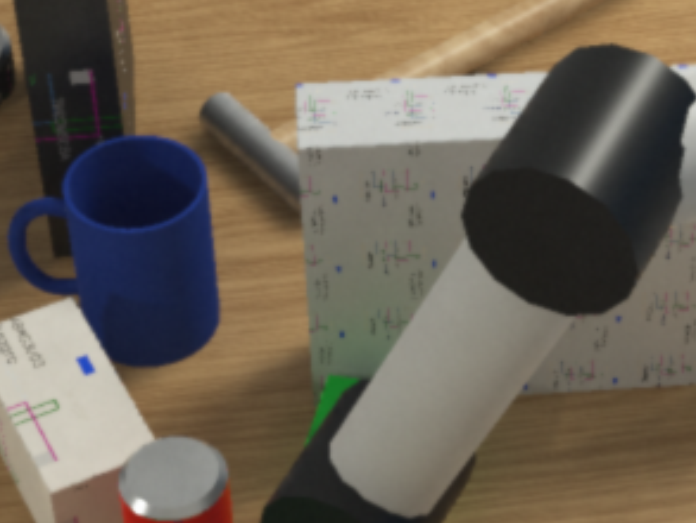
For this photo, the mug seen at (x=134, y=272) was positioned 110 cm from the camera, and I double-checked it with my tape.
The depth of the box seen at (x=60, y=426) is 105 cm.
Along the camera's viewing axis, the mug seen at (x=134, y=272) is 110 cm out.
